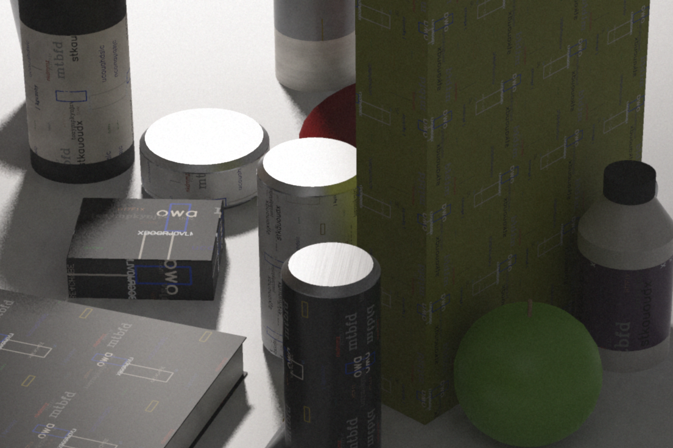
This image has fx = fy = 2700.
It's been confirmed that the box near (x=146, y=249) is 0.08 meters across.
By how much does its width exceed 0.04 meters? 0.04 meters.
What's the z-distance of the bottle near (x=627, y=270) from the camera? 1.31 meters.
